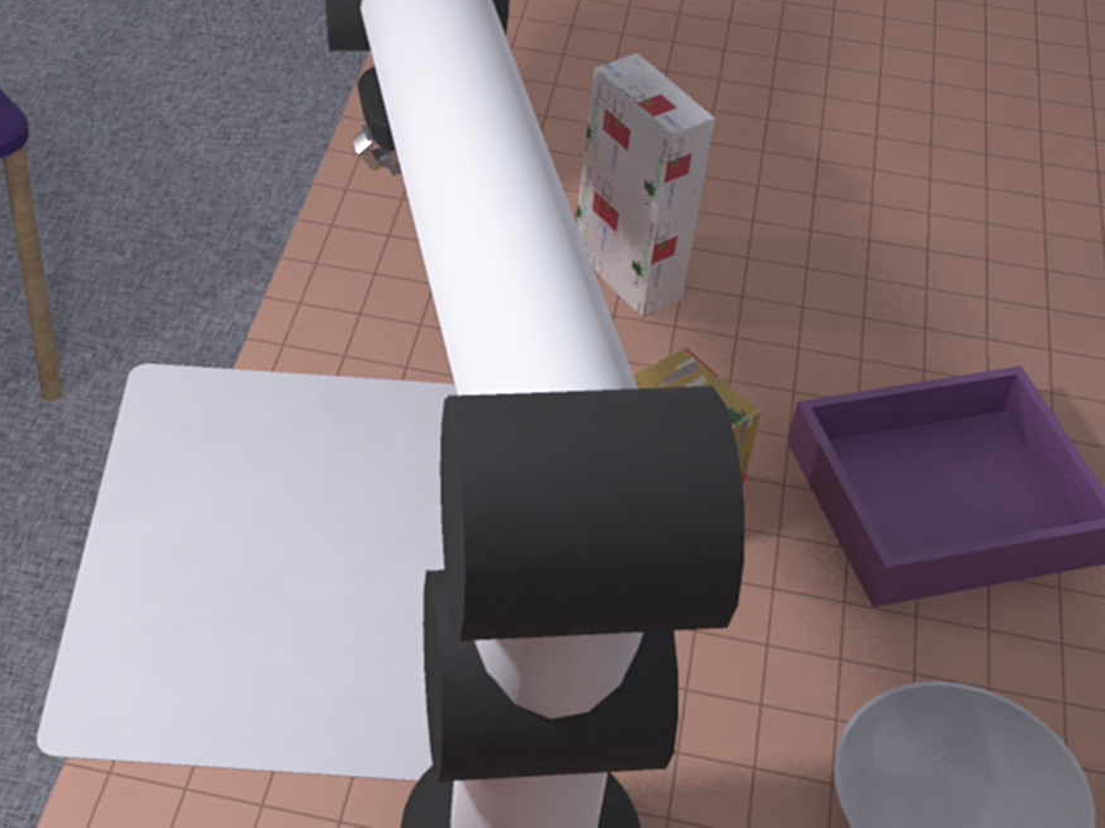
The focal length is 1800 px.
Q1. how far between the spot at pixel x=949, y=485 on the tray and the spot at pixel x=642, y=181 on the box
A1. approx. 0.31 m

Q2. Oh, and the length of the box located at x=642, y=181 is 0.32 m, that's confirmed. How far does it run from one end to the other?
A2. 0.32 m

